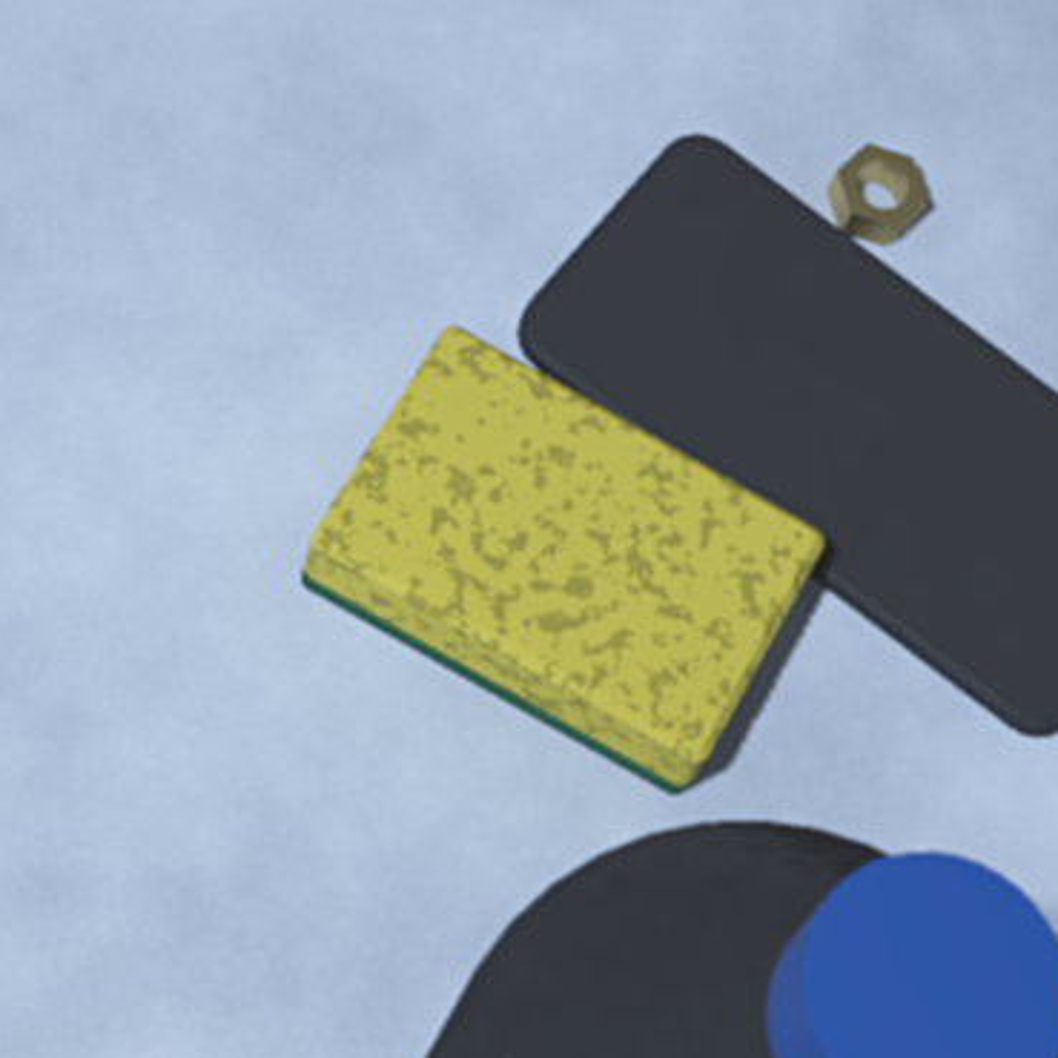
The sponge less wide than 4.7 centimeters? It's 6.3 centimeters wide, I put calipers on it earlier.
No.

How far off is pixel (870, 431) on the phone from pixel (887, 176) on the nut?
Approximately 6.7 centimeters.

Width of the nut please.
Approximately 2.4 centimeters.

